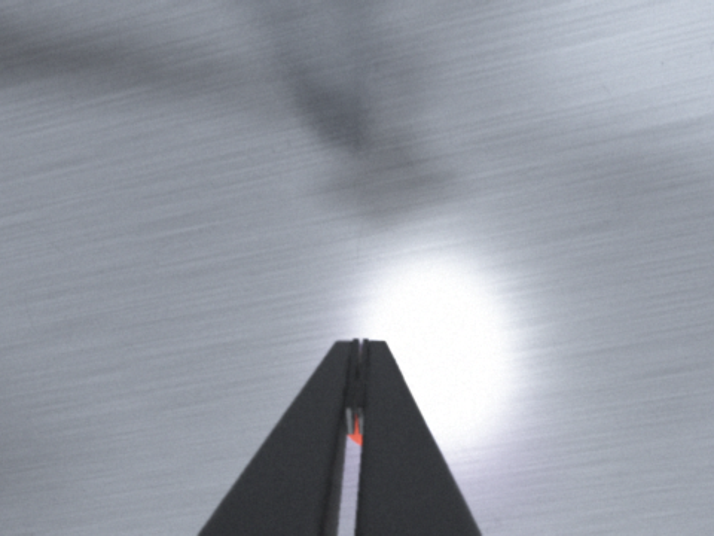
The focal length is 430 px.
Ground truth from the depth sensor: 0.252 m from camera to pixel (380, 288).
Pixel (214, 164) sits 0.232 m from the camera.
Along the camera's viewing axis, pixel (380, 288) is 0.252 m out.
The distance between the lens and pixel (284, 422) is 0.124 m.
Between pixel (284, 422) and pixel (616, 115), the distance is 0.206 m.
